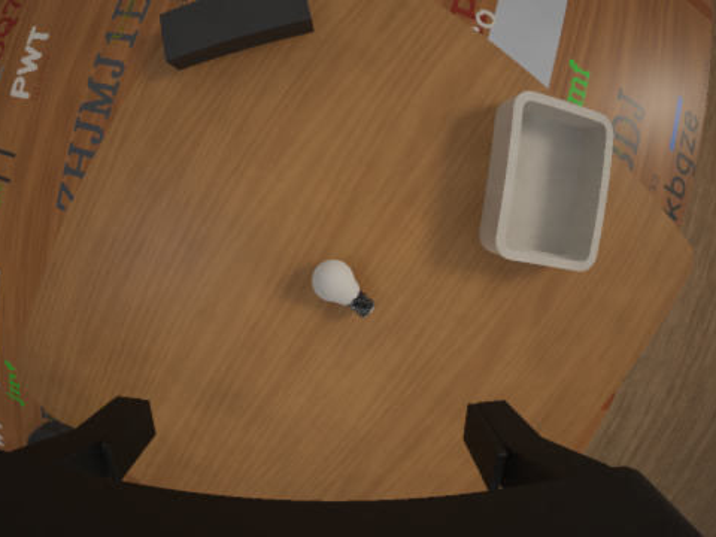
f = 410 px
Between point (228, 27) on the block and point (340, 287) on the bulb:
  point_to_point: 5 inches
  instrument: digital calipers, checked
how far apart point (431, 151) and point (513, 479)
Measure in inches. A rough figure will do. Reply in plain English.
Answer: It comes to 6 inches.
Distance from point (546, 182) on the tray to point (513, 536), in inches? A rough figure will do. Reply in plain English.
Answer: Straight line: 8 inches.
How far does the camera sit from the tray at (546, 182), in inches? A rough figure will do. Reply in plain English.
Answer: The depth is 7 inches.
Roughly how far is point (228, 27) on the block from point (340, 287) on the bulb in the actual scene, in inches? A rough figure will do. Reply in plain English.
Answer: 5 inches
